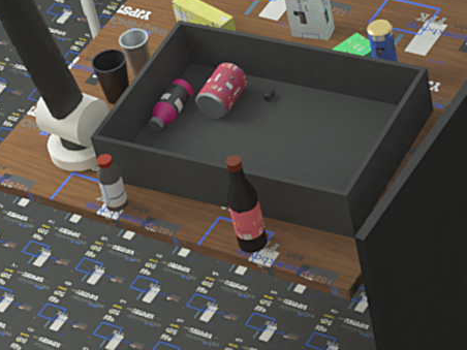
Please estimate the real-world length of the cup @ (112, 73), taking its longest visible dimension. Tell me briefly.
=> 0.1 meters, roughly.
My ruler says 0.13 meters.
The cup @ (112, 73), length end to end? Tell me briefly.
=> 0.13 meters.
